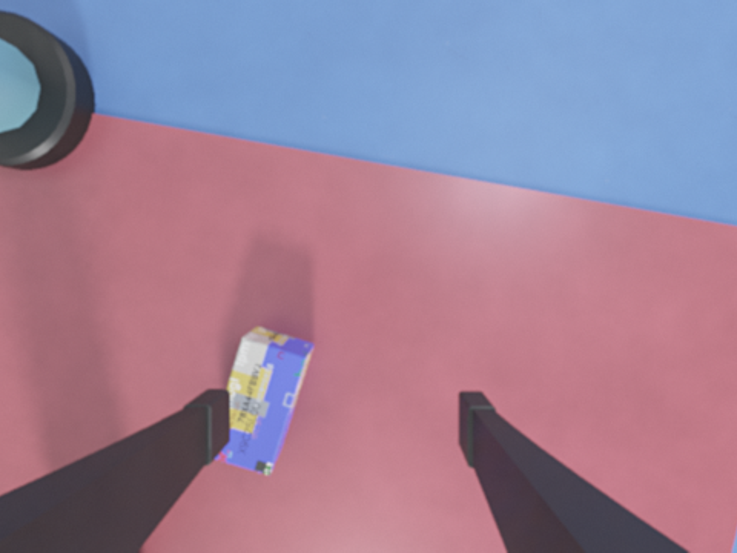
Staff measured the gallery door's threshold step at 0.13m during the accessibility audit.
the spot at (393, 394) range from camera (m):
0.29
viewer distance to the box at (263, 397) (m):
0.26
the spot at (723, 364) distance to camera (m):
0.29
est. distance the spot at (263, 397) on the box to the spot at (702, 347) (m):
0.29
